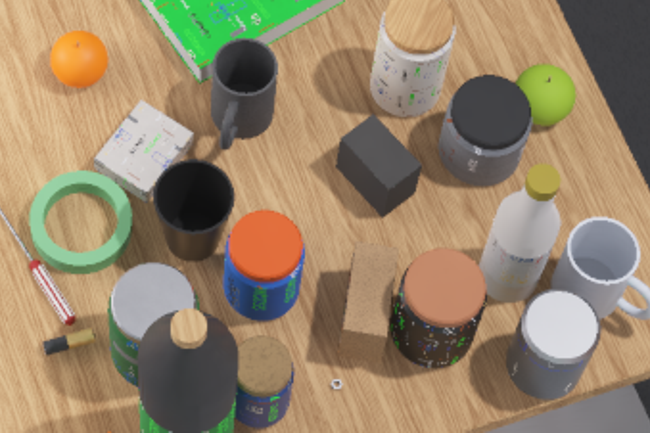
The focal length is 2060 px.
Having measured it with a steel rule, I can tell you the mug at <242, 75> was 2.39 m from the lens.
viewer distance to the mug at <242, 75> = 2.39 m
